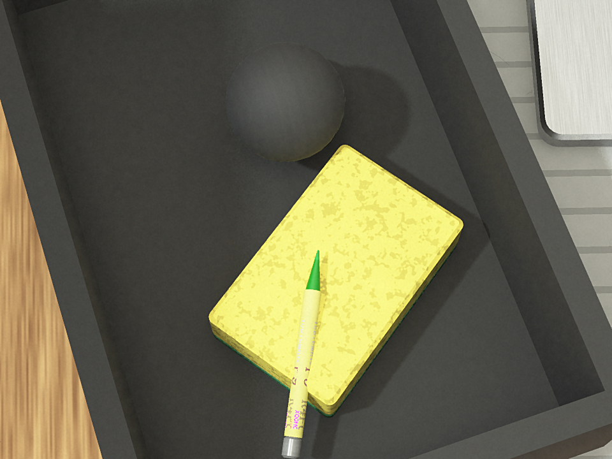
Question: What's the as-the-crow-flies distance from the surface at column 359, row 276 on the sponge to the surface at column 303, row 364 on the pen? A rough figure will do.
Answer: 5 centimetres.

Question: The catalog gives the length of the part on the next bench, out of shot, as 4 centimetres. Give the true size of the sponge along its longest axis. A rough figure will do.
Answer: 10 centimetres.

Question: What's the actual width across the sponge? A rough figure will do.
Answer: 7 centimetres.

